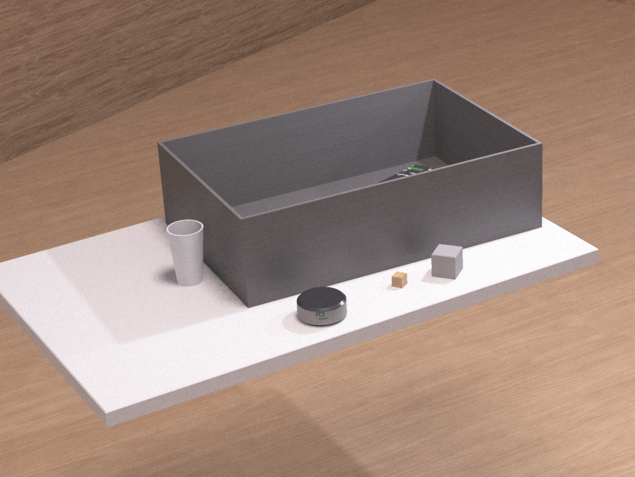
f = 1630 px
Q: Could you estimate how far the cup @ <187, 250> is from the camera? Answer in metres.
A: 2.87
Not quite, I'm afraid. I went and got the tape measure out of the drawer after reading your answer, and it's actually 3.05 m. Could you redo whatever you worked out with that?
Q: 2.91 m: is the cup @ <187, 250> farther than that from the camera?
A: yes
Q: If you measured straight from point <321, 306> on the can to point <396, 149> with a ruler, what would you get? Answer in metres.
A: 0.71
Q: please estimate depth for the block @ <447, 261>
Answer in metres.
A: 3.04
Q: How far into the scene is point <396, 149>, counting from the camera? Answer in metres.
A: 3.52
